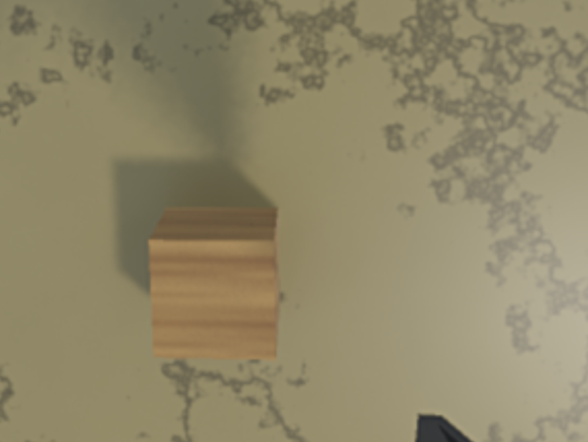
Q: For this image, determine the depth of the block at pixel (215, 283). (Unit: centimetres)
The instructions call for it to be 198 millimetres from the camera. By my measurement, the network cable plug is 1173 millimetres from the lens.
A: 22.4 centimetres
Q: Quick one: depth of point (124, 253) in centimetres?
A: 25.2 centimetres
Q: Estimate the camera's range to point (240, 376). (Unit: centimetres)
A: 26.1 centimetres
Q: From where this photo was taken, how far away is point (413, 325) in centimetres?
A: 25.6 centimetres
